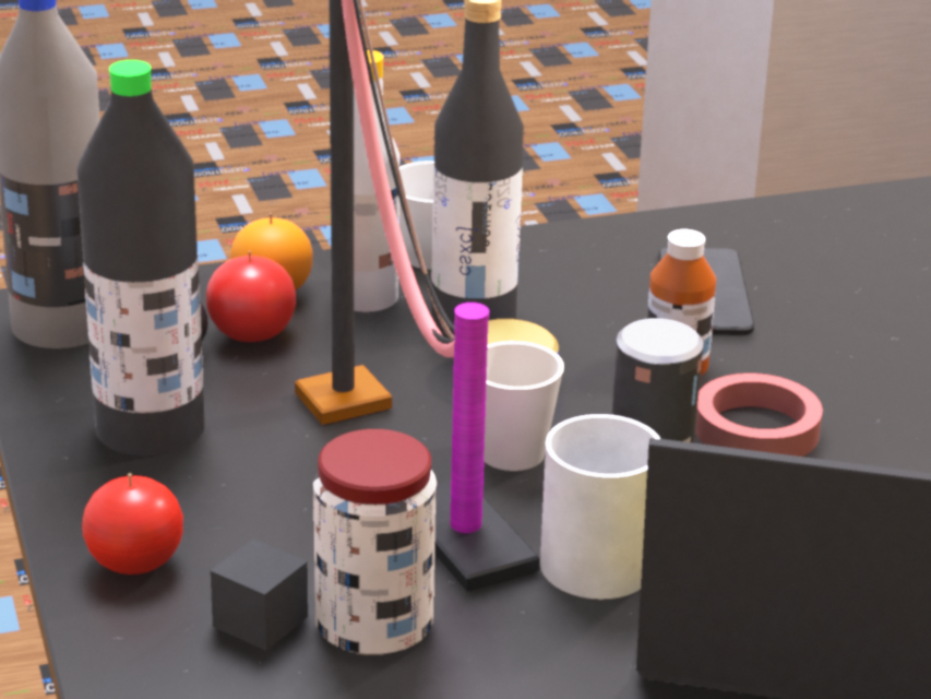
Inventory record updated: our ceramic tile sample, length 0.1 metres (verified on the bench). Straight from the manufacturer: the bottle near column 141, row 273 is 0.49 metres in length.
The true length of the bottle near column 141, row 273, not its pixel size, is 0.49 metres.
